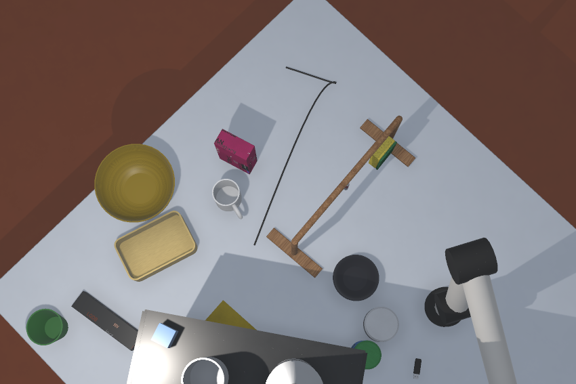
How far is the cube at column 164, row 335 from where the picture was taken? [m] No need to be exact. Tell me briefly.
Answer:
1.4 m from the camera.
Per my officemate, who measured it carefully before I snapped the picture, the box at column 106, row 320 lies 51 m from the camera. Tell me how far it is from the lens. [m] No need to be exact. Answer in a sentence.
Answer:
It looks closer to 1.9 m, so I'd double-check that 51 m.
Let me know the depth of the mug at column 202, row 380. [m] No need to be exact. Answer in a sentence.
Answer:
It's about 1.4 m away.
